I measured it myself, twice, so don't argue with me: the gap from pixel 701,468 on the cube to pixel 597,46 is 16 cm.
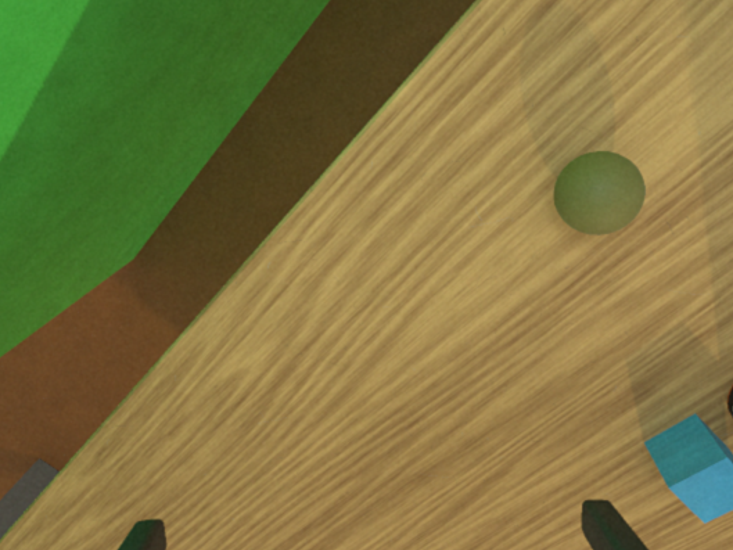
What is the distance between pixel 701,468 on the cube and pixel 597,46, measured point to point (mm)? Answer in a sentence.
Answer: The distance from pixel 701,468 on the cube to pixel 597,46 is 160 millimeters.
